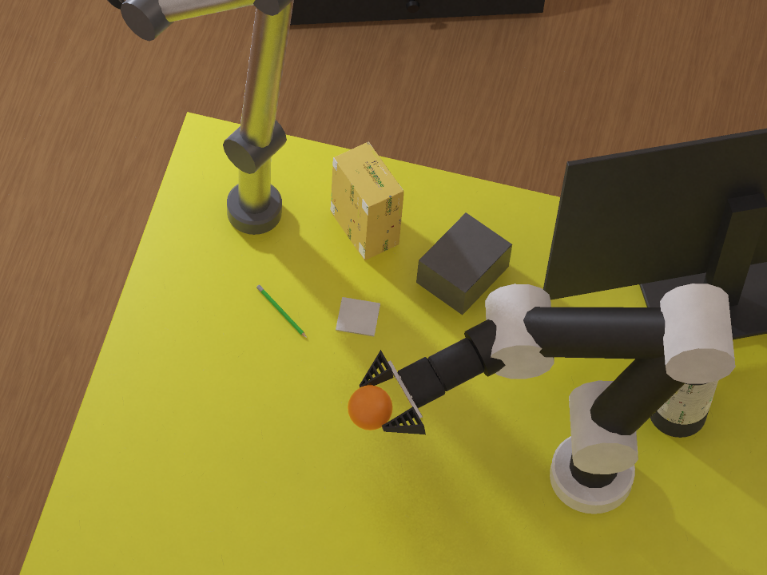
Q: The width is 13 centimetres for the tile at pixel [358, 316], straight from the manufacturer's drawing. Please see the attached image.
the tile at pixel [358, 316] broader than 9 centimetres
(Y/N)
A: Y
